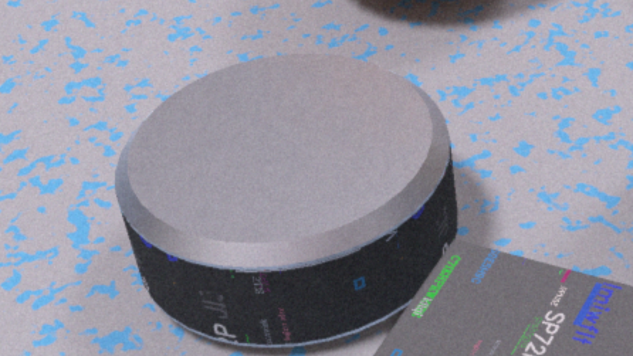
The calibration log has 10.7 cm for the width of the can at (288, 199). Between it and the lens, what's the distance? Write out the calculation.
Physical span ≈ 10.7 cm, as given
Edges: (129, 240), (451, 160)
Span in pixels = √((451 − 129)² + (240 − 160)²) = 332 px
Focal length ≈ 1460 px
Distance = focal length × physical span ÷ span in pixels = 1460 × 10.7 ÷ 332 = 47.1 cm
